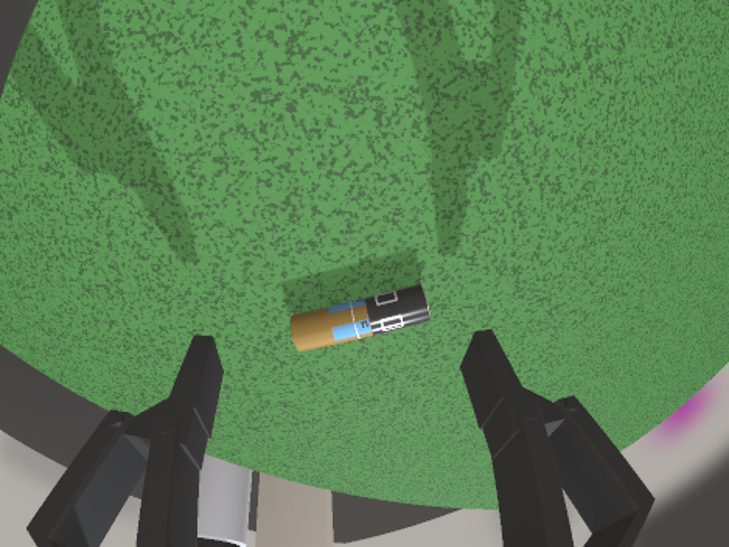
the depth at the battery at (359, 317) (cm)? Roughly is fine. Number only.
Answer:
13
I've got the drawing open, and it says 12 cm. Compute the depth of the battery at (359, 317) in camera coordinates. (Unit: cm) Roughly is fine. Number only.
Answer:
12
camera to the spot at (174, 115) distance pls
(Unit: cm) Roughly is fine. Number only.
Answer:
8
